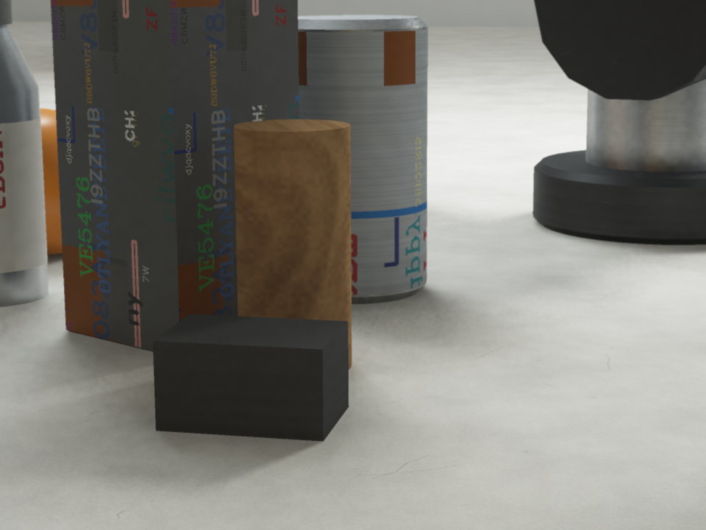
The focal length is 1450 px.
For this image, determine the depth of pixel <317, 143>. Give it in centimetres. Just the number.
50.1
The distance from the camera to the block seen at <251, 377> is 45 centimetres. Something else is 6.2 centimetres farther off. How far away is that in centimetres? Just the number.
51.2
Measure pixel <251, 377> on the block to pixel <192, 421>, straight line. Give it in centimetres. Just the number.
2.5
